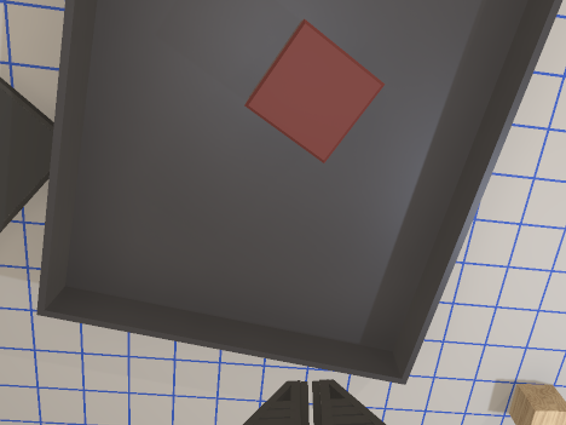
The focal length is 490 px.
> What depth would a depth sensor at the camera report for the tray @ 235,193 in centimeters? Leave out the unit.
29
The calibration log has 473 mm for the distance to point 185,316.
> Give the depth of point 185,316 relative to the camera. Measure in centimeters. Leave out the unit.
47.3
